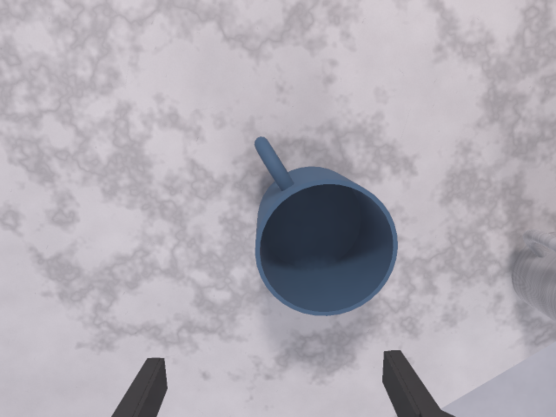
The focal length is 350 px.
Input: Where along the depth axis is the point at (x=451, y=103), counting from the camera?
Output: Roughly 0.286m
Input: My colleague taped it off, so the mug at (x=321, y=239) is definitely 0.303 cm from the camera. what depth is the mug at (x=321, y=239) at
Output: That 0.303 cm doesn't fit this picture. I'd estimate 0.303m.
